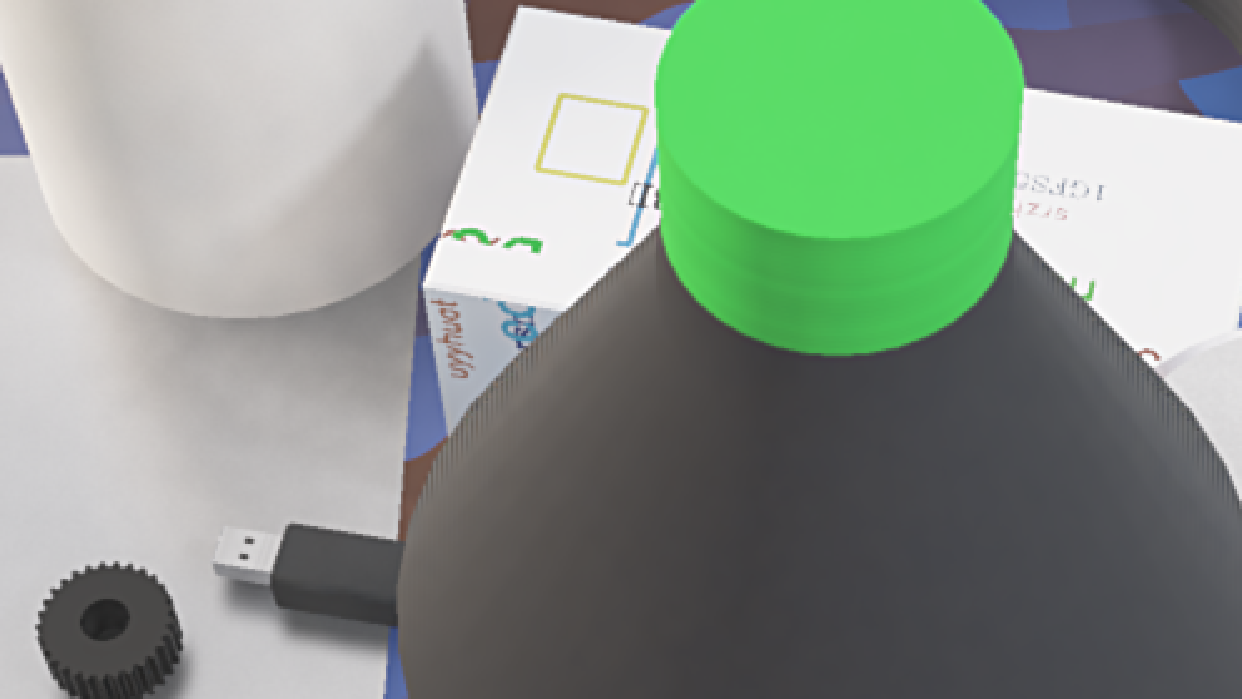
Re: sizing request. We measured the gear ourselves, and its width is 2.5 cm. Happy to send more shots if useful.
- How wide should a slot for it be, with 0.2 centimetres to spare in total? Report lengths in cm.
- 2.7 centimetres
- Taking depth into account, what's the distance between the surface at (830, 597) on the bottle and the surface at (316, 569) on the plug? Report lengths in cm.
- 33.1 centimetres
